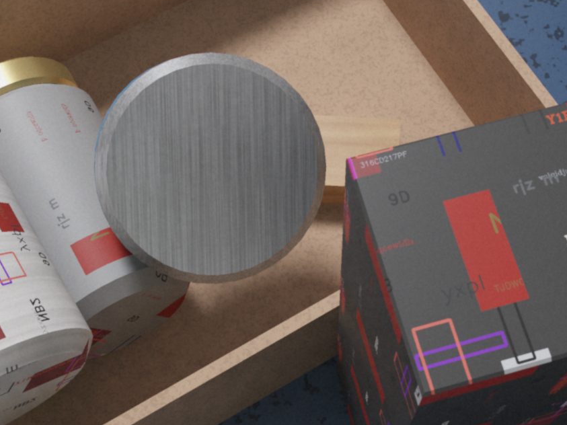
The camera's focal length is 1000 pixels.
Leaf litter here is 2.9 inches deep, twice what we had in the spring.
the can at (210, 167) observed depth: 14.3 inches
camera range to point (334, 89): 19.2 inches
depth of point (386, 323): 9.4 inches
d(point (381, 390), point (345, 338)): 2.7 inches
